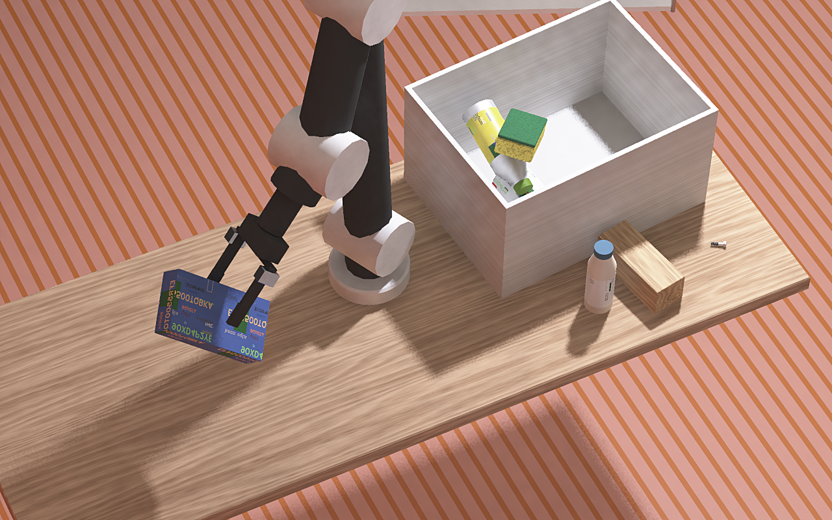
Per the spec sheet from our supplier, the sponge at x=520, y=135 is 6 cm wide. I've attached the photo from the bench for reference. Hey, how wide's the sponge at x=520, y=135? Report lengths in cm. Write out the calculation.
Real span = 6.0 cm (as stated)
So the width is 6.0 cm.
